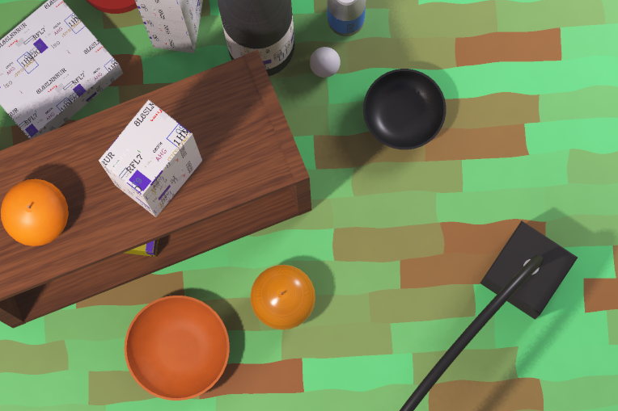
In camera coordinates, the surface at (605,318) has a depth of 2.4 m.
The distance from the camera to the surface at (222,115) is 2.19 m.
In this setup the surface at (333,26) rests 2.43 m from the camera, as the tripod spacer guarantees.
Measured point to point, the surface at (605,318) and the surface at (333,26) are 0.51 m apart.
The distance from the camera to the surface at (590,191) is 2.42 m.
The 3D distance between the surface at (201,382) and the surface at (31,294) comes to 0.25 m.
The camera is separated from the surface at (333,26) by 2.43 m.
